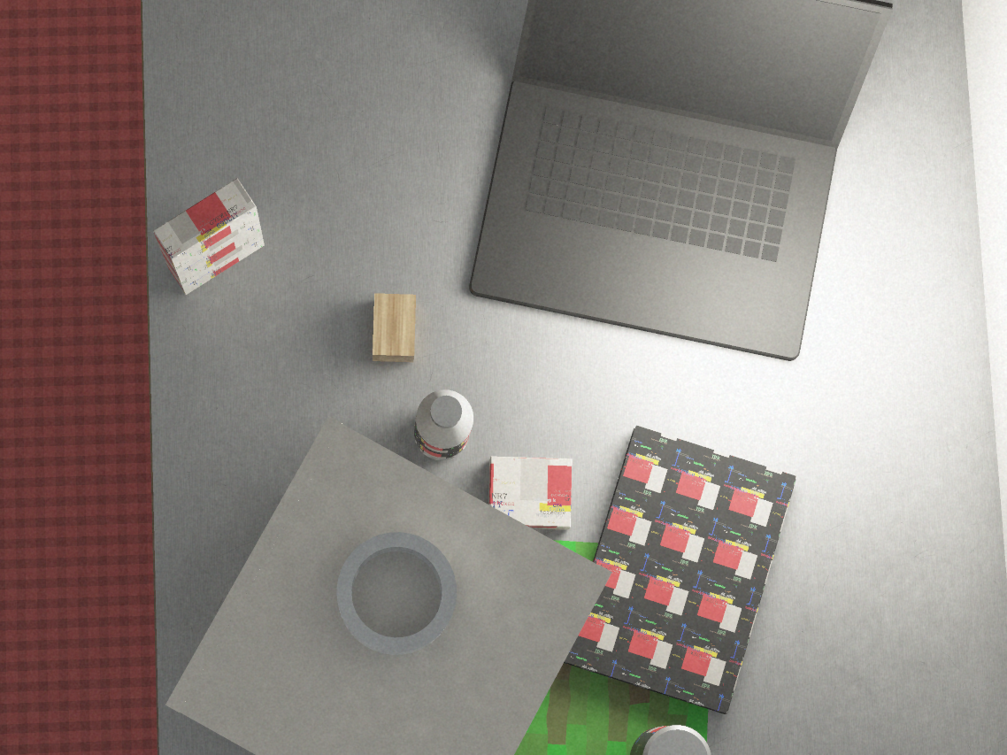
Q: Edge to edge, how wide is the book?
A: 0.17 m.
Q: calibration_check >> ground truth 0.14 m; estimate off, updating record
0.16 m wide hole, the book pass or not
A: Yep.
